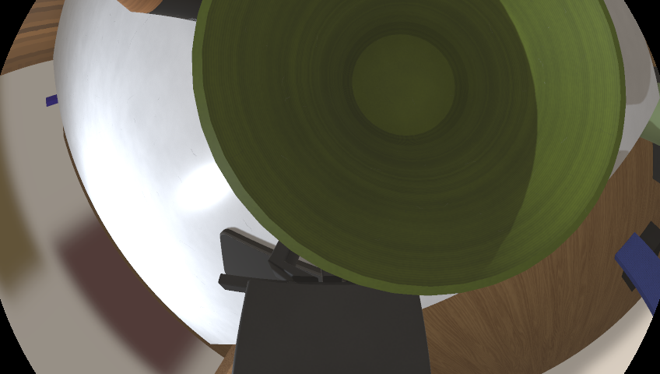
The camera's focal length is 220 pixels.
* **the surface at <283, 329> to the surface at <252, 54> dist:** 0.088m
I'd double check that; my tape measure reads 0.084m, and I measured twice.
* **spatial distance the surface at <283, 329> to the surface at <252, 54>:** 0.084m
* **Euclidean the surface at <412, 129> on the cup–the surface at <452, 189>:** 0.055m
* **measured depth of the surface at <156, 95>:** 0.141m
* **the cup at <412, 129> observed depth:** 0.104m
